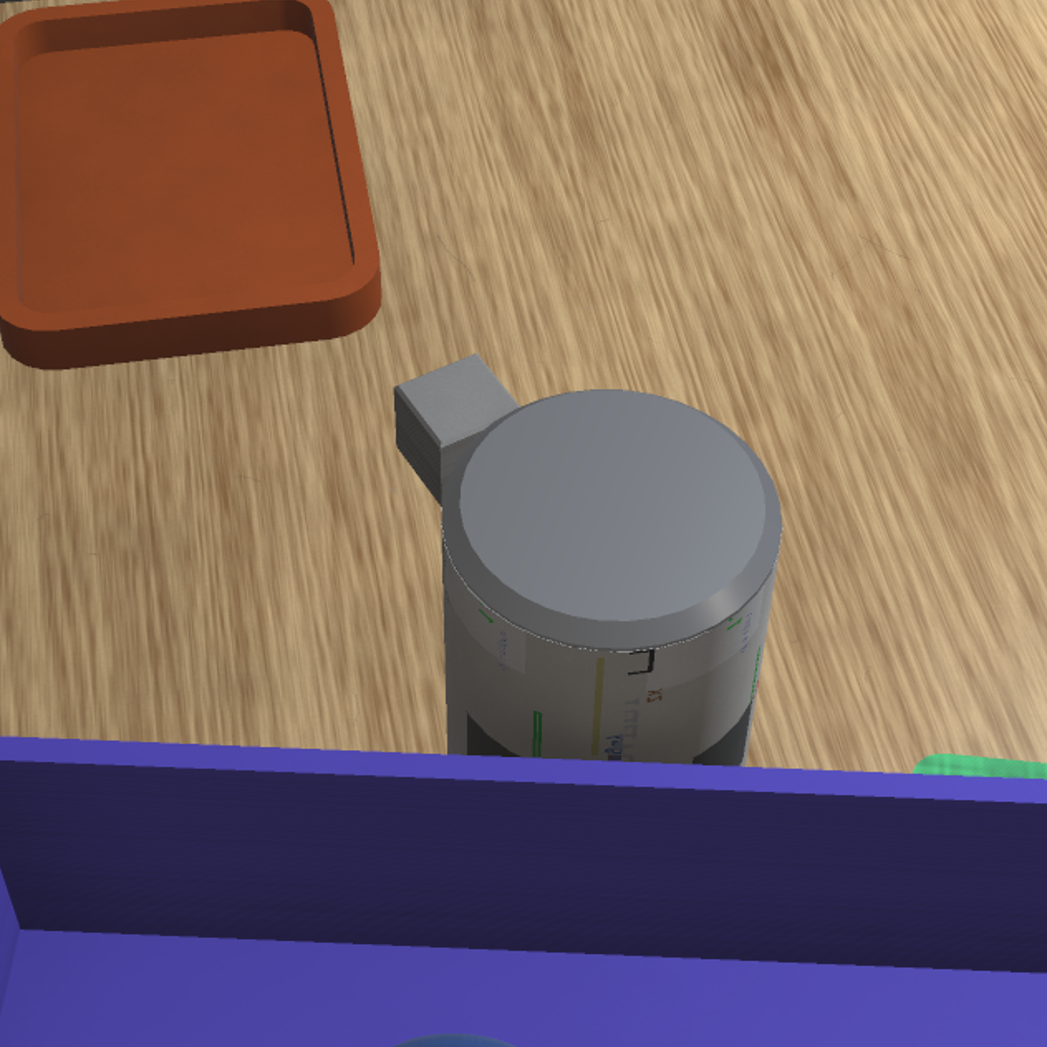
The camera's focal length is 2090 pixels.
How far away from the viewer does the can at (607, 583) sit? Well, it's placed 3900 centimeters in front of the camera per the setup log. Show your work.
3900 centimeters can't be right, so I'll go by the picture.
Actual size ≈ 7.0 cm
Edge pixels: (442, 568), (773, 582)
Size in the image = √((773 − 442)² + (582 − 568)²) = 331 px
Distance = focal length × actual size / size in the image = 2090 × 7.0 / 331 = 44.2 cm
